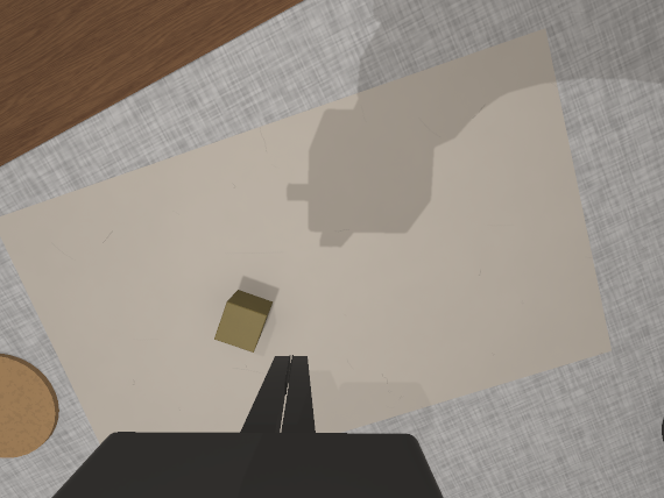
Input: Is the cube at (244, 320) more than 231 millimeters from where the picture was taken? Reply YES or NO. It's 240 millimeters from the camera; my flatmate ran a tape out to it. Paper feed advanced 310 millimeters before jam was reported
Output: YES
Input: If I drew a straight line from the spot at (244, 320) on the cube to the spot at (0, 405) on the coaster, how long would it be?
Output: about 280 millimeters
